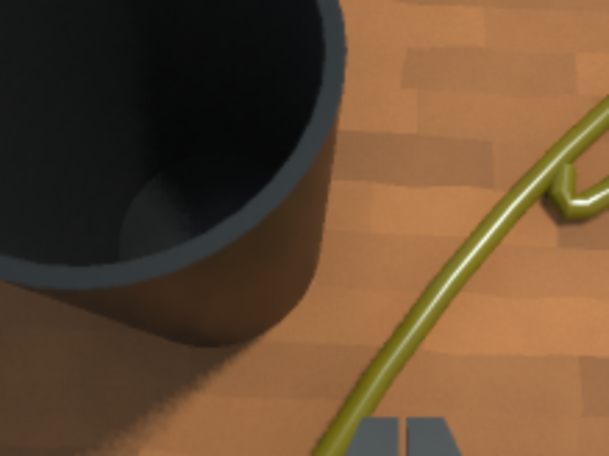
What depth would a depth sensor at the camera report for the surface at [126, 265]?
around 11.4 centimetres

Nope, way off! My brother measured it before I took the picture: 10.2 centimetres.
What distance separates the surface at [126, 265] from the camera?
10.2 centimetres

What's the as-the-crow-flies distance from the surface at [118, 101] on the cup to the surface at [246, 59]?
around 2.6 centimetres

